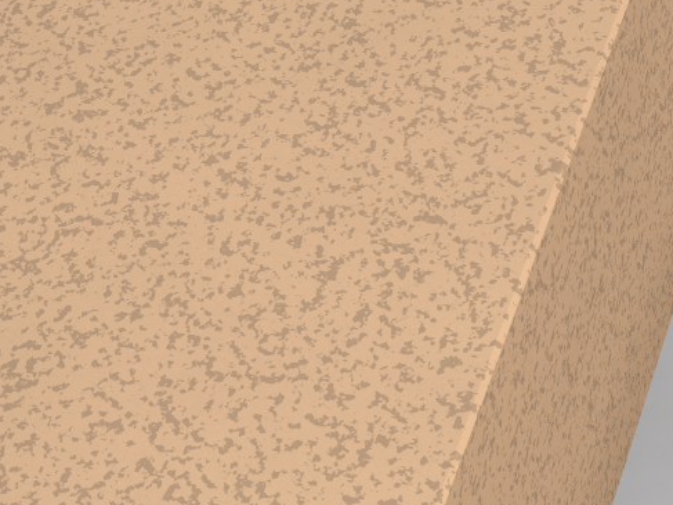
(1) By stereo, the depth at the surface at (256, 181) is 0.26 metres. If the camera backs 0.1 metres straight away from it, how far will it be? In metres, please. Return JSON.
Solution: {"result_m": 0.36}
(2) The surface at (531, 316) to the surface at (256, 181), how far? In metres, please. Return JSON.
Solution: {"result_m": 0.04}
